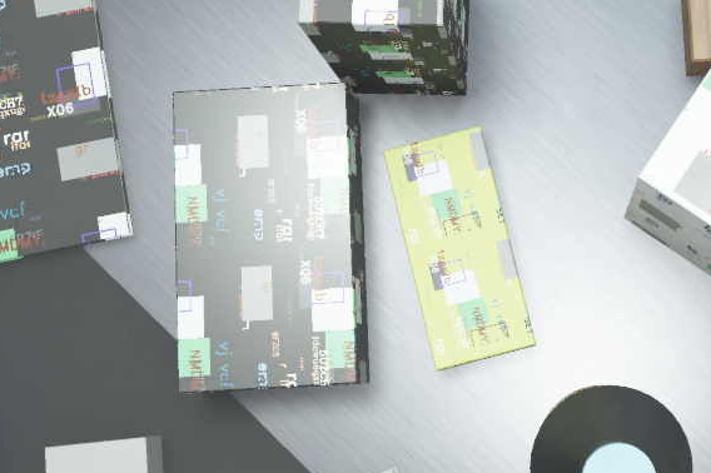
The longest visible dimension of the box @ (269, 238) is 0.165 m.
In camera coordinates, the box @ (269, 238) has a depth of 0.944 m.
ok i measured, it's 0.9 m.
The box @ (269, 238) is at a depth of 0.9 m.
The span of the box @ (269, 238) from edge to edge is 0.098 m.
